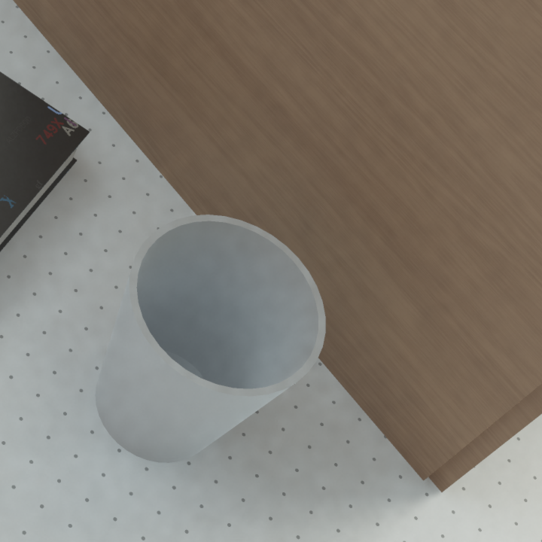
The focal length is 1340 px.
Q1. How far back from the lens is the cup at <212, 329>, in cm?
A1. about 57.4 cm

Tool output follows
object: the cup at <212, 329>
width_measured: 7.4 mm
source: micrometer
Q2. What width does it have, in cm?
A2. It looks closer to 7.4 cm, so I'd double-check that 7.4 mm.

